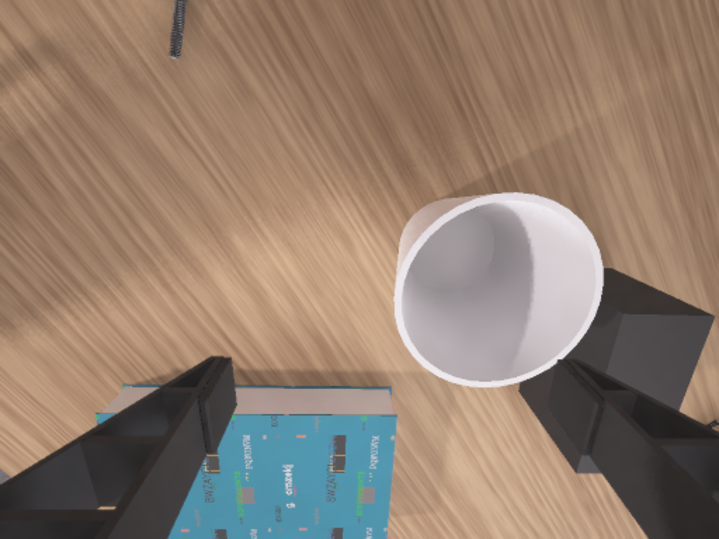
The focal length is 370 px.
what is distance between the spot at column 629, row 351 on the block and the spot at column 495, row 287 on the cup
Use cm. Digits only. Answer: 7
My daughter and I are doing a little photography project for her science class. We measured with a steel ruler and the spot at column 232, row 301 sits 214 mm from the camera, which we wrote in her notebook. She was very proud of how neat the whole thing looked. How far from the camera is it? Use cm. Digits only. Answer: 21.4
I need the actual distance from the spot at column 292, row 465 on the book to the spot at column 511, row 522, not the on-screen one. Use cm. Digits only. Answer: 18.3
